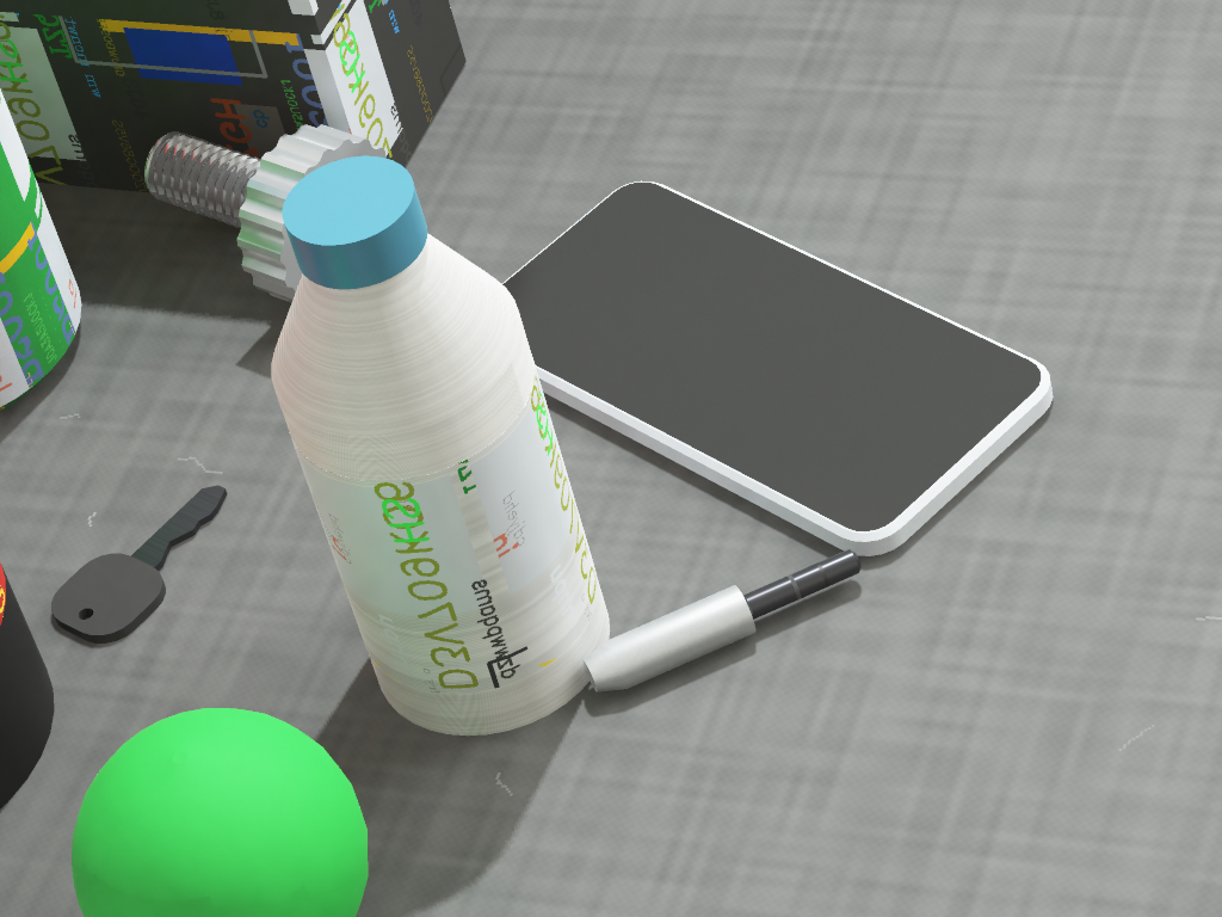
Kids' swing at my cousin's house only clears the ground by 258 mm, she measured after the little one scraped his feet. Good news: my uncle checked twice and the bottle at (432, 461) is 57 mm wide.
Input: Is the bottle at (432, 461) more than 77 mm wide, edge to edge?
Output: no
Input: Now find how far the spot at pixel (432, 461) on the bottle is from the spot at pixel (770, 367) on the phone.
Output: 148 mm
